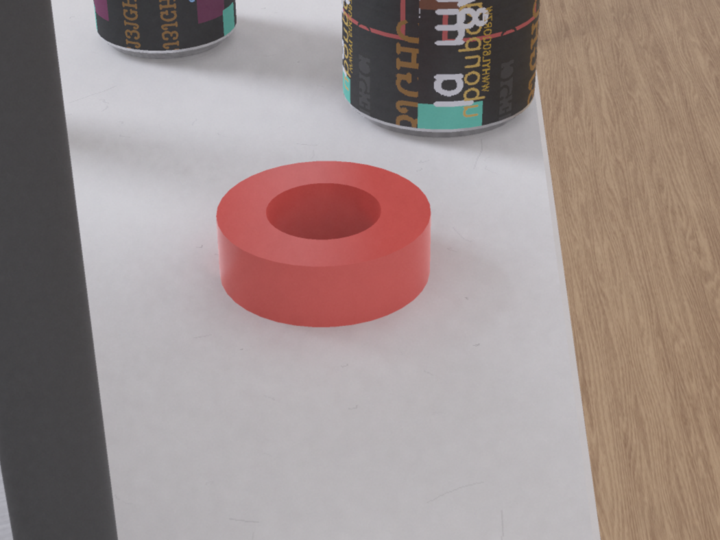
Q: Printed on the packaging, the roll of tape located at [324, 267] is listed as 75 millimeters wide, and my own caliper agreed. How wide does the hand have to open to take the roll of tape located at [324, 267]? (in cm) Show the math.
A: Physical size = 7.5 cm (your figure)
Answer: 7.5 cm
